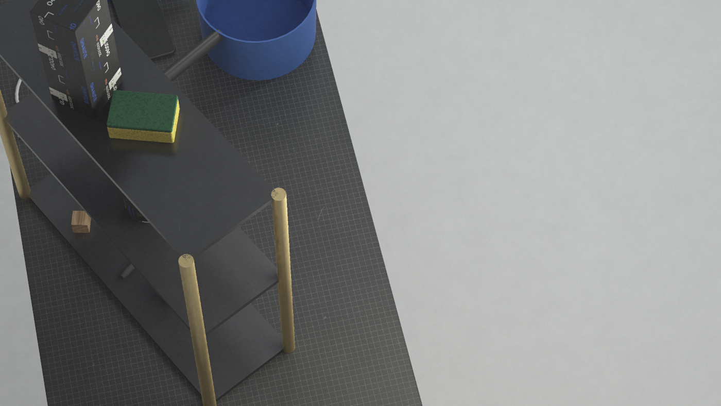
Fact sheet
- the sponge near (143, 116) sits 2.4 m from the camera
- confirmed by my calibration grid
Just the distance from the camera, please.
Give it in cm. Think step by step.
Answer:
Distance = 240.0 cm (given)
There's nothing to calculate: the depth is 240.0 cm.
